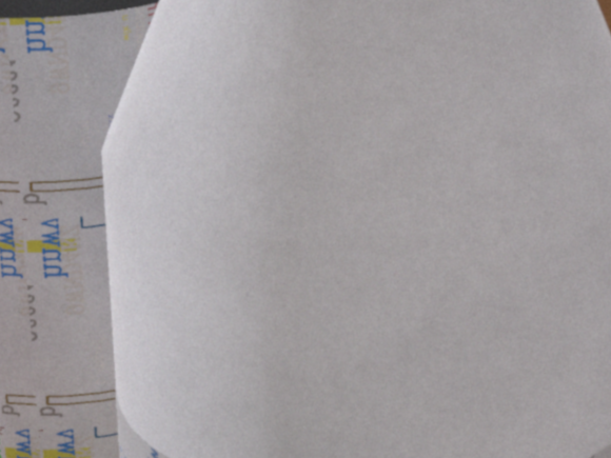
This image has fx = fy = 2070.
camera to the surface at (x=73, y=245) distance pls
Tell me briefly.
The z-distance from the camera to the surface at (x=73, y=245) is 479 mm.
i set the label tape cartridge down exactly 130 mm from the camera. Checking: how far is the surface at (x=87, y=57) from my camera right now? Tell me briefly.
The depth of the surface at (x=87, y=57) is 463 mm.
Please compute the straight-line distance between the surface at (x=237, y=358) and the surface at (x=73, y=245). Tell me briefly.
Measured point to point, the surface at (x=237, y=358) and the surface at (x=73, y=245) are 222 mm apart.
